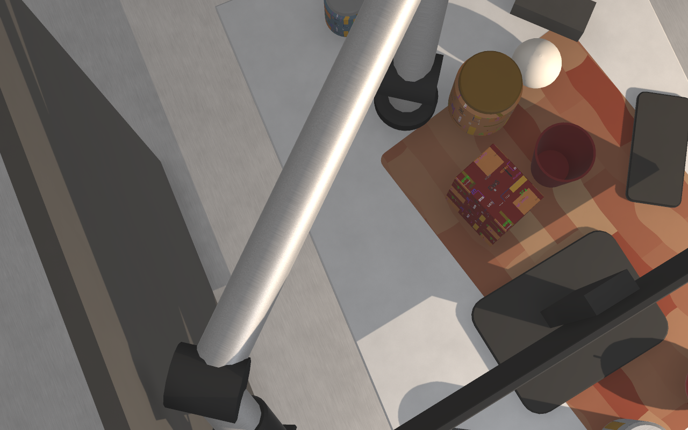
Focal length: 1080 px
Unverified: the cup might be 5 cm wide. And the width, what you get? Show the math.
Depth ≈ 136.8 cm
Edges: (531, 163), (593, 143)
Size in pixels = √((593 − 531)² + (163 − 143)²) = 65 px
Real size = depth × size in pixels / focal length = 136.8 × 65 / 1080 = 8.2 cm
